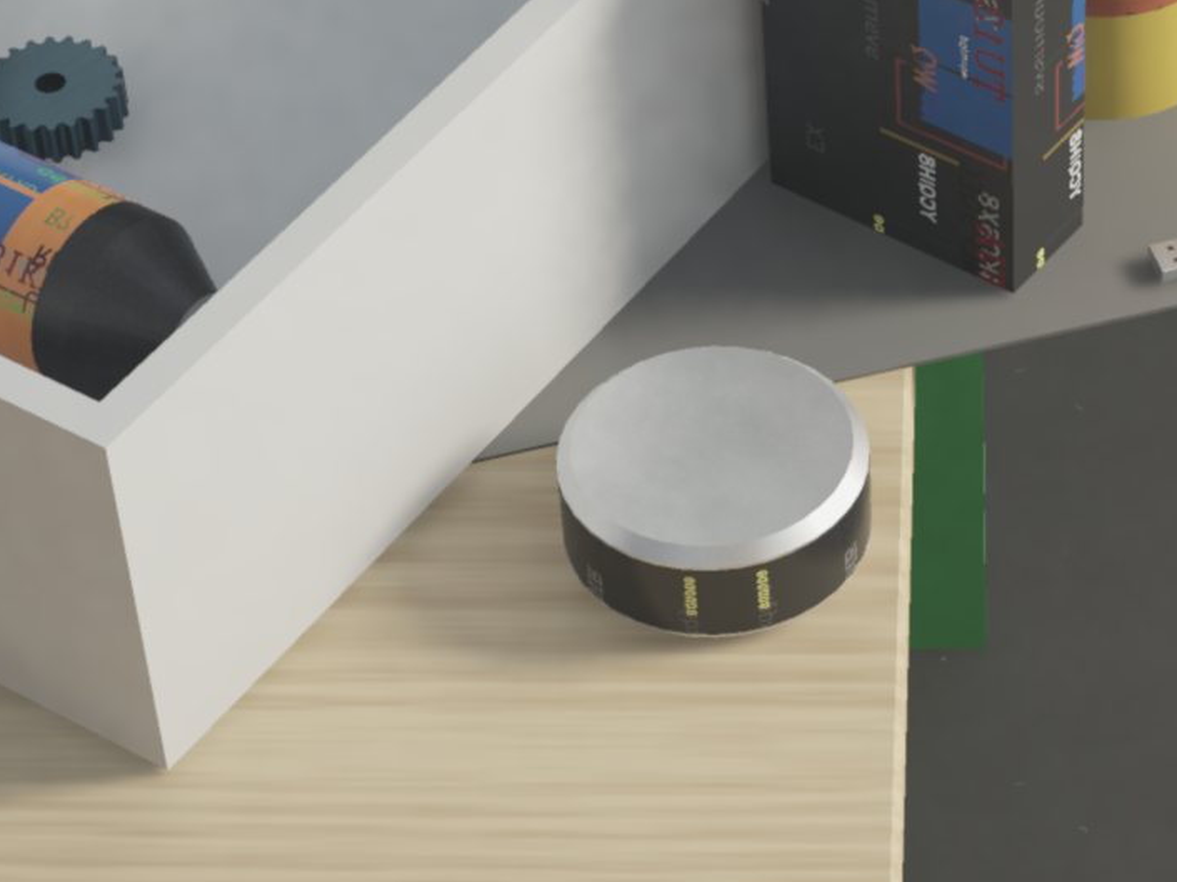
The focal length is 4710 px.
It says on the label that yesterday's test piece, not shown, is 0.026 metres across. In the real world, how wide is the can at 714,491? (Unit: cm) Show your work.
Distance from the camera ≈ 126.5 cm
Endpoints: (559, 491), (871, 491)
Size in pixels = 871 − 559 = 312 px
Actual size = distance from the camera × size in pixels / focal length = 126.5 × 312 / 4710 = 8.4 cm
